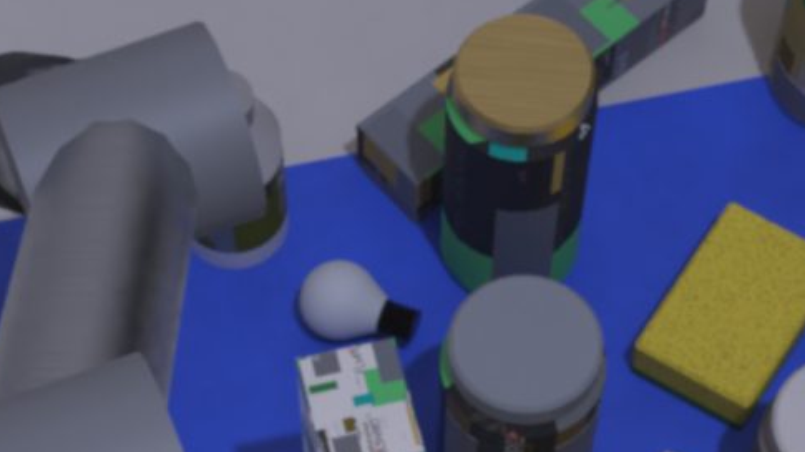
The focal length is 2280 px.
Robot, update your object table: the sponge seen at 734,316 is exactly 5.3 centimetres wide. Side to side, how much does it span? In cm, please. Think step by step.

Actual span ~ 5.3 cm, as given
So the width is 5.3 cm.
